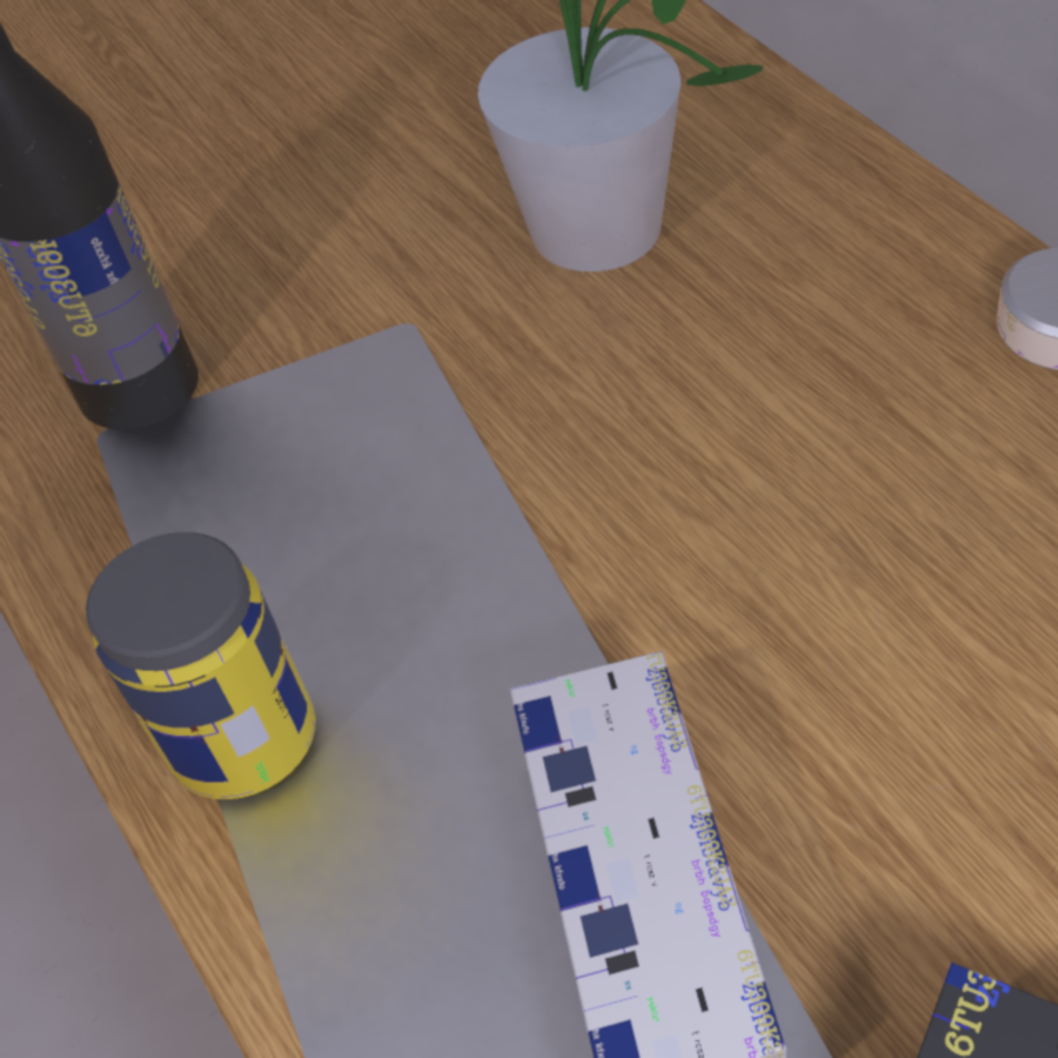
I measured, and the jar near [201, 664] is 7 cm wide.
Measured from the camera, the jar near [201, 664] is 62 cm away.
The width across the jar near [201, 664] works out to 7 cm.
